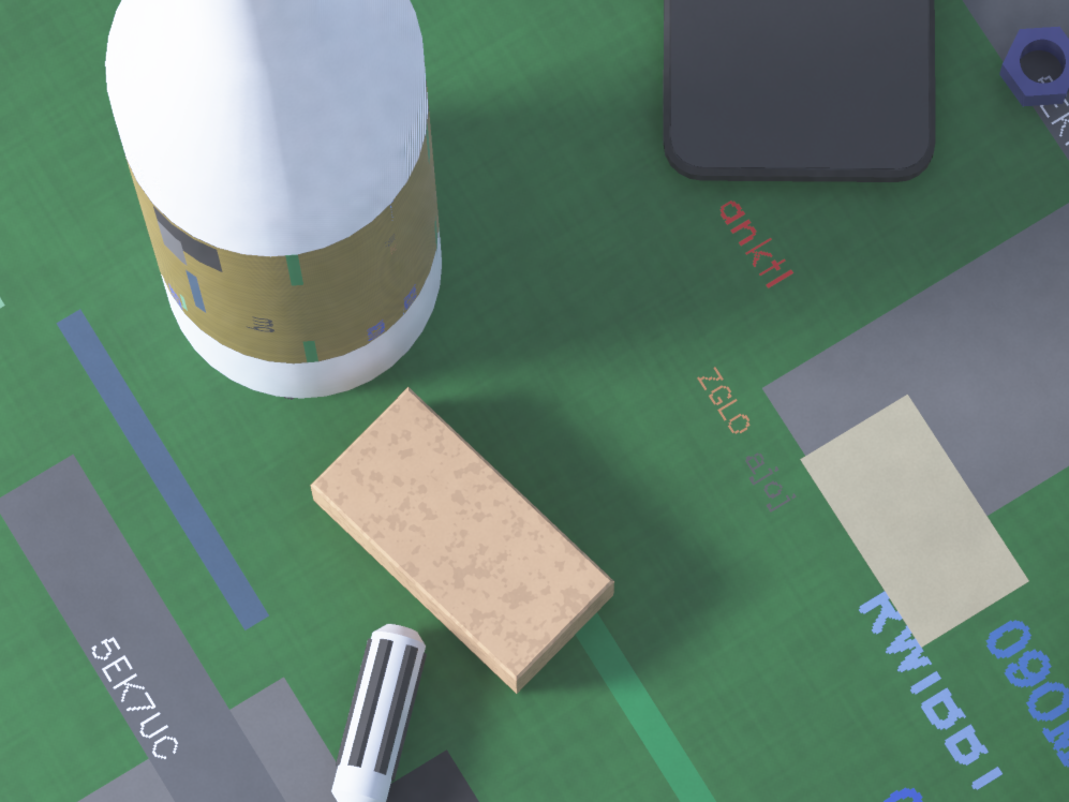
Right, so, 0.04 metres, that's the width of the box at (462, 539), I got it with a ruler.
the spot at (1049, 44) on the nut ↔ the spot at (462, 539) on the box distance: 0.22 metres
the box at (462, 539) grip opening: 0.04 metres
